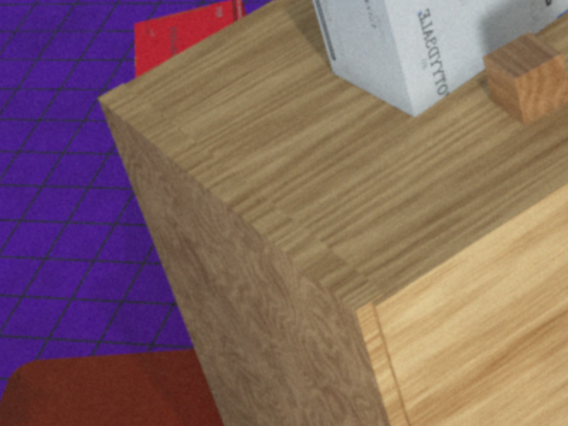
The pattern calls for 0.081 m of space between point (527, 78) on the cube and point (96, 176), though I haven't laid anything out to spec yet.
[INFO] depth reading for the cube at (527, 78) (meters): 0.808
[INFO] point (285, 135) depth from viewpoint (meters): 0.857
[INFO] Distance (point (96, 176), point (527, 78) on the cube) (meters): 0.689
